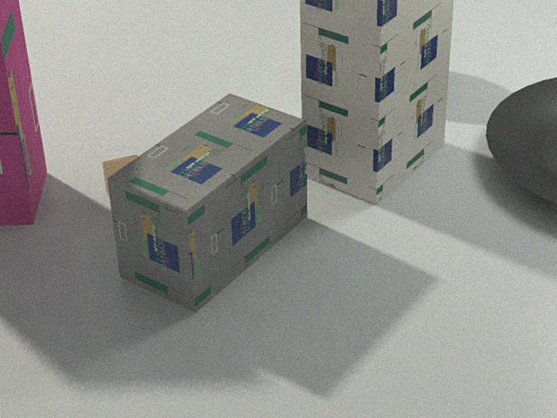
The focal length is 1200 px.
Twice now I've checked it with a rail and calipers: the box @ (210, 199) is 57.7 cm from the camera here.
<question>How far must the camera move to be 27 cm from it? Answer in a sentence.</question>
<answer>Going by the figure you gave, it's 30.7 cm.</answer>
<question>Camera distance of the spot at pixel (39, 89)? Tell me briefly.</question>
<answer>Depth: 78.7 cm.</answer>
